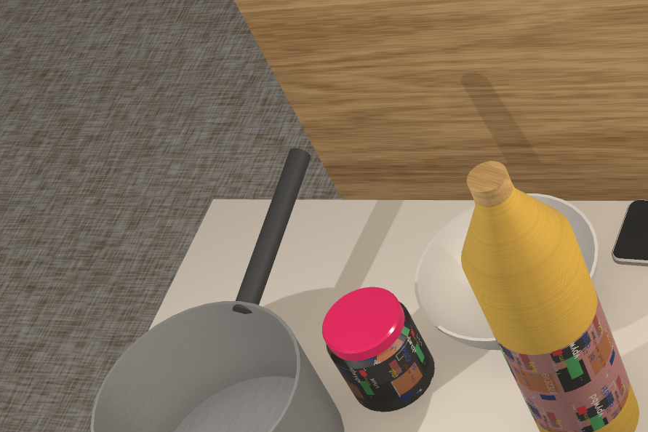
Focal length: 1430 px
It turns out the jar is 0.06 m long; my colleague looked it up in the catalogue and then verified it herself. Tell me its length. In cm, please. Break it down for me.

Actual span: about 6.0 cm (given)
So the length is 6.0 cm.
